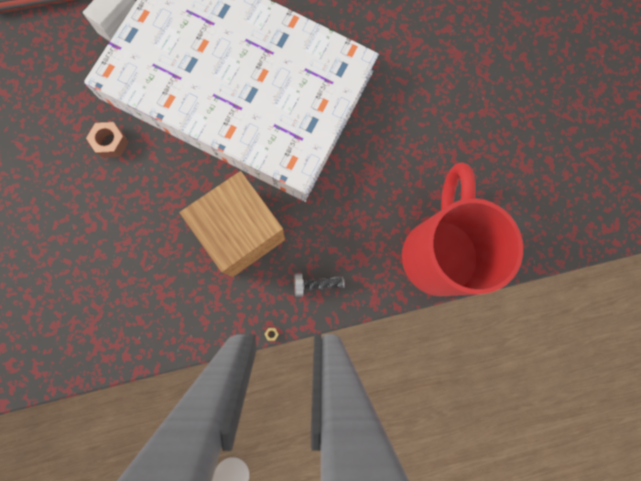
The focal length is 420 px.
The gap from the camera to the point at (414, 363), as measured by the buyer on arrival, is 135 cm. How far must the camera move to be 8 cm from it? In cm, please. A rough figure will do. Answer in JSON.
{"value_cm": 127}

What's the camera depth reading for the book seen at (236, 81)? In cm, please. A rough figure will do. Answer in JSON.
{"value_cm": 41}

